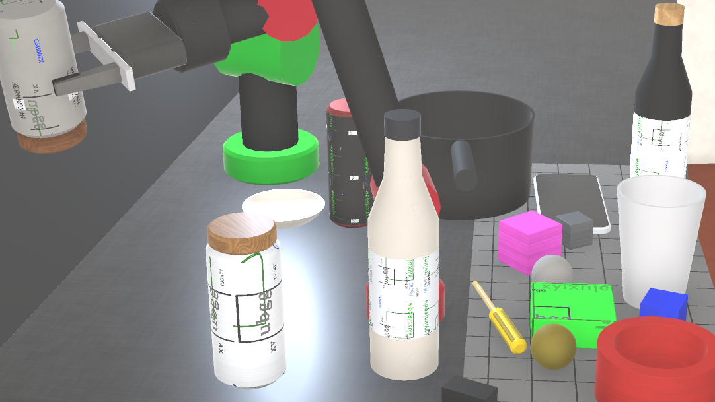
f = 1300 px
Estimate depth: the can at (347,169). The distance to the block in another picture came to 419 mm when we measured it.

around 1389 mm

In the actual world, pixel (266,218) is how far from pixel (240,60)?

around 451 mm

